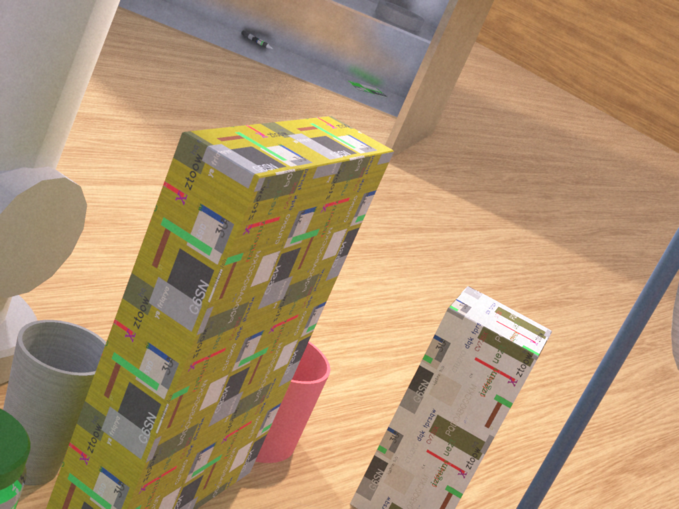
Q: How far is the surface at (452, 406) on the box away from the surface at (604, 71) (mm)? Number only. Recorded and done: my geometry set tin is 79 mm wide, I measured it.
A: 2921
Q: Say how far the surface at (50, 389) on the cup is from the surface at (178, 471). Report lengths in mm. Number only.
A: 102
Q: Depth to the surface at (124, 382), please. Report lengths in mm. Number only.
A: 628
